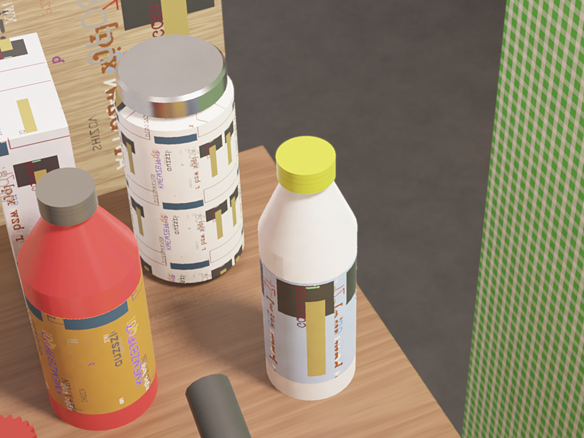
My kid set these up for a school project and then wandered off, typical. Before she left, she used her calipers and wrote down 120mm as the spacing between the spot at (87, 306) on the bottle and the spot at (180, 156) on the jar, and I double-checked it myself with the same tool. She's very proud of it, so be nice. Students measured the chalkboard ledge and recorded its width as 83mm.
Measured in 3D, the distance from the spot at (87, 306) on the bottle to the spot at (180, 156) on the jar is 120mm.
